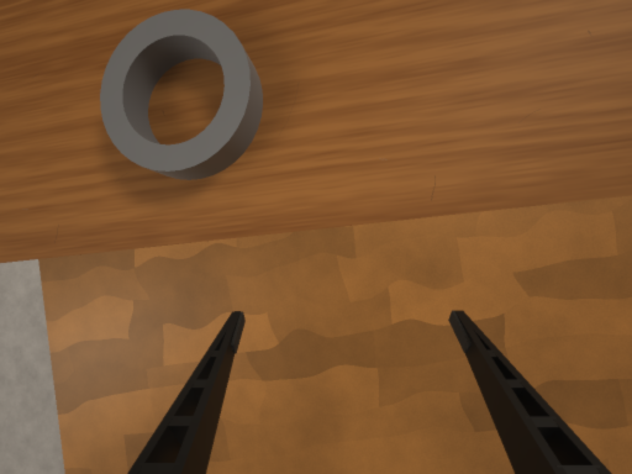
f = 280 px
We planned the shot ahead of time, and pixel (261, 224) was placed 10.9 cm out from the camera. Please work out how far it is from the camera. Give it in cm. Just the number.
10.9
